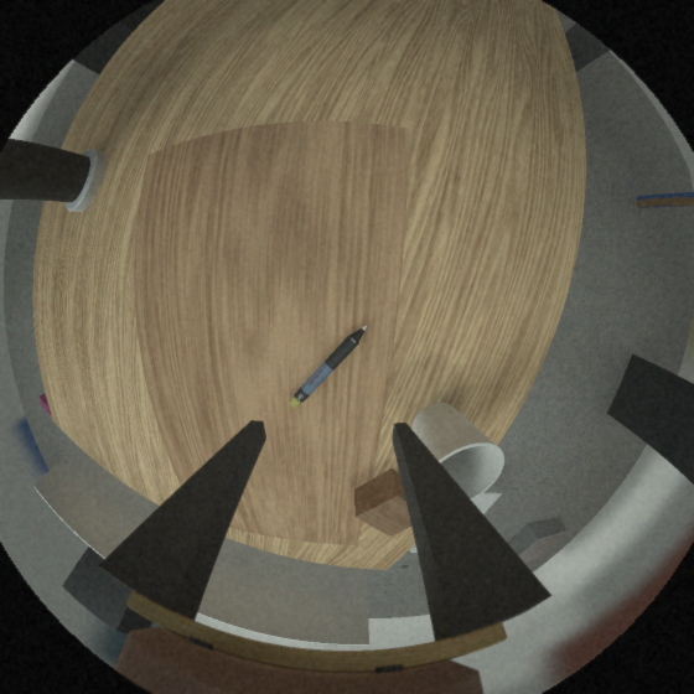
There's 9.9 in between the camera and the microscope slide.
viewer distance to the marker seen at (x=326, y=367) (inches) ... 7.9
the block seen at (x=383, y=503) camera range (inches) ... 8.3
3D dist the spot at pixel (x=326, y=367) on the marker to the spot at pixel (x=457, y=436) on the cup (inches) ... 4.6
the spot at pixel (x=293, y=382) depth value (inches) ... 8.6
